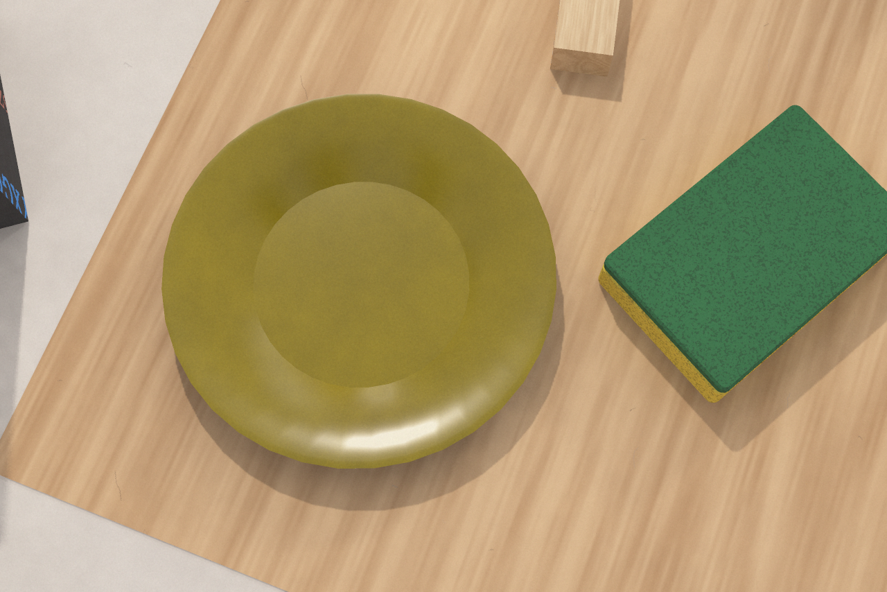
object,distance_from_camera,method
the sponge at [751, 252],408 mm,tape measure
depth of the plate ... 424 mm
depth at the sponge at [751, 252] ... 408 mm
